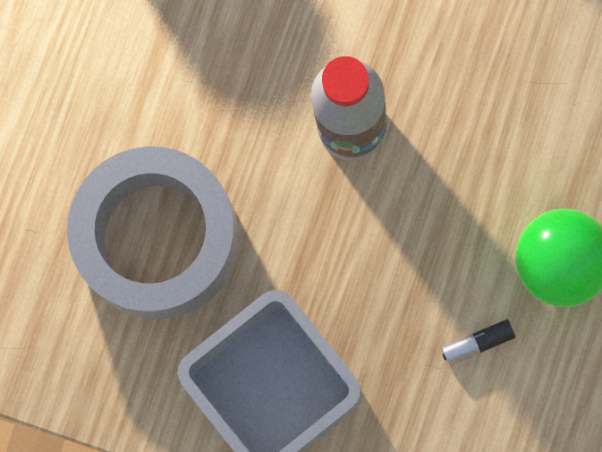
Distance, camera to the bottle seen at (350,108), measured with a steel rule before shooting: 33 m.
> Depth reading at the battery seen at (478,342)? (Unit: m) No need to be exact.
1.5 m.
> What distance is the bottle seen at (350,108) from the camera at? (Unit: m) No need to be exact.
I think there's been a mix-up: it looks like 1.4 m, not 33 m.
